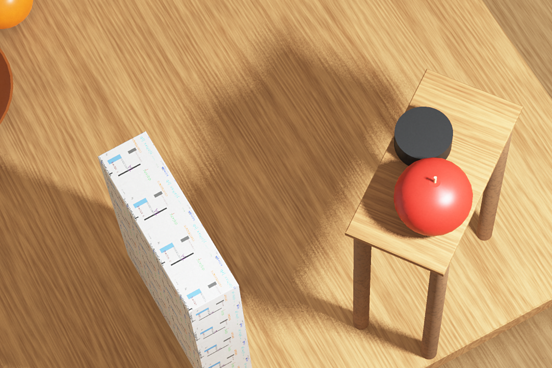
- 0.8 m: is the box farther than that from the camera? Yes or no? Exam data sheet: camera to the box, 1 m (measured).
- Yes.
